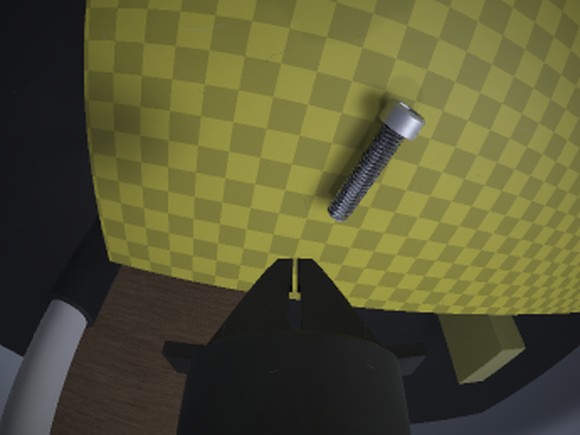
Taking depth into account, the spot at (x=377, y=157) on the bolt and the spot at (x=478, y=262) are 21.4 cm apart.
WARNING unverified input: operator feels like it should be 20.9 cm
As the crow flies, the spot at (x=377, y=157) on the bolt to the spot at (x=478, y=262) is 21.4 cm.
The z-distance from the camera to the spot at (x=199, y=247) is 30.9 cm.
